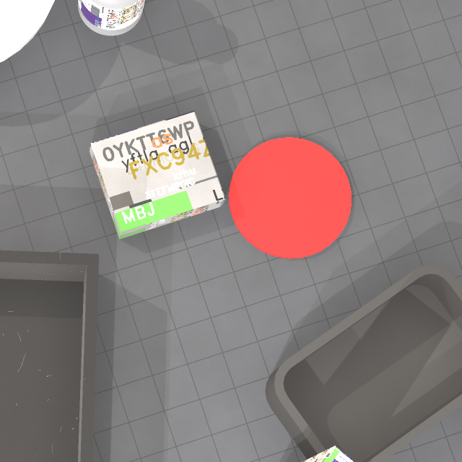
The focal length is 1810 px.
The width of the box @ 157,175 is 0.09 m.
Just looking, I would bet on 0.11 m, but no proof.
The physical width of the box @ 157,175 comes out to 0.09 m.
